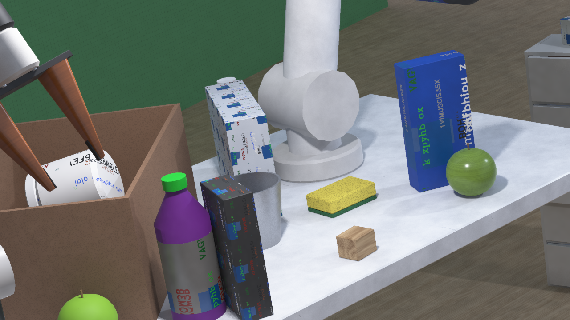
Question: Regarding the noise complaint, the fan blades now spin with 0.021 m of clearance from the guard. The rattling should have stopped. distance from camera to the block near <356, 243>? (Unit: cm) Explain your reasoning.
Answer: Physical span ≈ 5.0 cm
Edges: (337, 246), (375, 240)
Span in the image = √((375 − 337)² + (246 − 240)²) = 38 px
Focal length ≈ 1380 px
Depth = focal length × physical span ÷ span in the image = 1380 × 5.0 ÷ 38 = 181.6 cm
